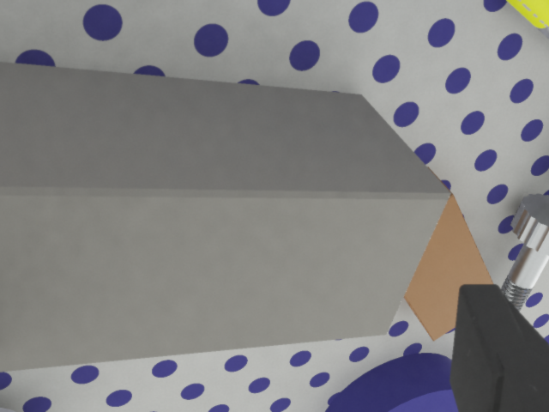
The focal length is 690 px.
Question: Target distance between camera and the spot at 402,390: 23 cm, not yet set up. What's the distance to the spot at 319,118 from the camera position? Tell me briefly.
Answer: 17 cm.

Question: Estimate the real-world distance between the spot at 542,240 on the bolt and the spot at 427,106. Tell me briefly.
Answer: Looks like 6 cm.

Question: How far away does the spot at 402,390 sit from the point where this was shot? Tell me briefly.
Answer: About 26 cm.

